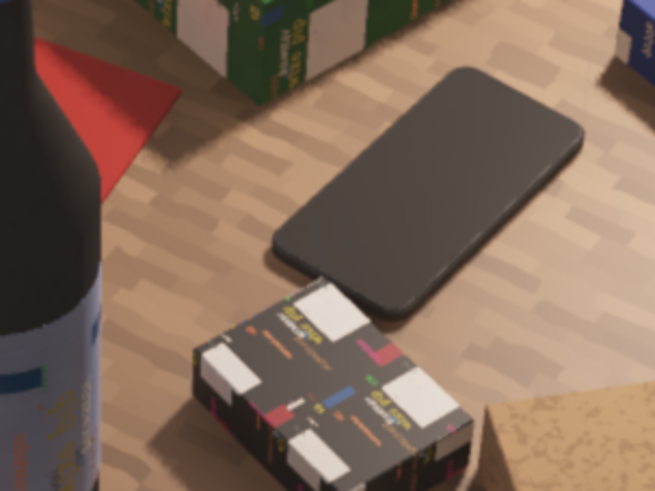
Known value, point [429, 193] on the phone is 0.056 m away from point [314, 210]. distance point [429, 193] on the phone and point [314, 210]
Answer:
0.056 m
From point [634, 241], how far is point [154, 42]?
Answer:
0.263 m
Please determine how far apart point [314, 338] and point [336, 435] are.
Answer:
0.057 m
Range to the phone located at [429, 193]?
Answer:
1.613 m
